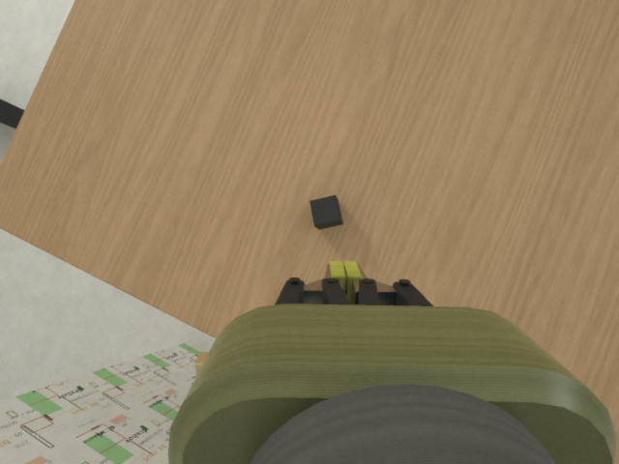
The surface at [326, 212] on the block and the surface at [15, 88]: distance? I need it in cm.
189.5
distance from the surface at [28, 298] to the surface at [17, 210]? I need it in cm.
120.4
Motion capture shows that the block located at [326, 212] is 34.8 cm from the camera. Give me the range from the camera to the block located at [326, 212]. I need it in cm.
34.8
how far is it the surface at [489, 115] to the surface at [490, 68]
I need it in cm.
5.2
